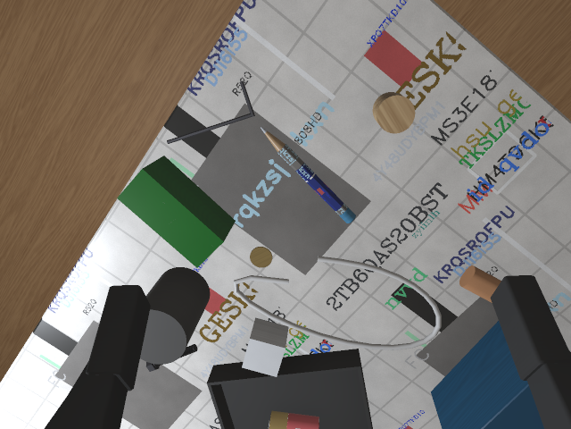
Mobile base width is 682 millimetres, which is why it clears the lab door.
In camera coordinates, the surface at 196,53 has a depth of 1195 millimetres.
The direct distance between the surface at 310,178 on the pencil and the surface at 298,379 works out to 214 millimetres.
